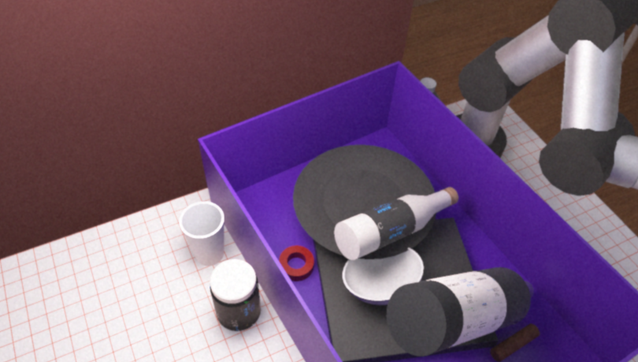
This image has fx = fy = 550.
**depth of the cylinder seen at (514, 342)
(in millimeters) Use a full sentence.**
The distance from the camera to the cylinder seen at (514, 342) is 841 mm.

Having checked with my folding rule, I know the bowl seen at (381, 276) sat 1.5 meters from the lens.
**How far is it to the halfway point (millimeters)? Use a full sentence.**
Going by the figure you gave, it's 750 mm.

